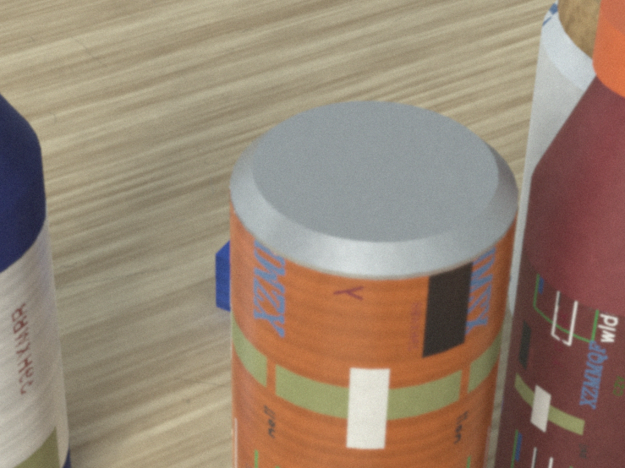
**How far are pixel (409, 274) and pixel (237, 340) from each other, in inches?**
2 in

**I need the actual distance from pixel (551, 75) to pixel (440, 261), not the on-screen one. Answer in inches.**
5 in

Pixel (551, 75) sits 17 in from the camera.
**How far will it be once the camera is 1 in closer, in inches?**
16 in

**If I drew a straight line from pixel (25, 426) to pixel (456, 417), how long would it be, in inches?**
5 in

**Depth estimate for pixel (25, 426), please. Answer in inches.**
16 in

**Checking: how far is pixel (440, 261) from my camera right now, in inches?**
12 in

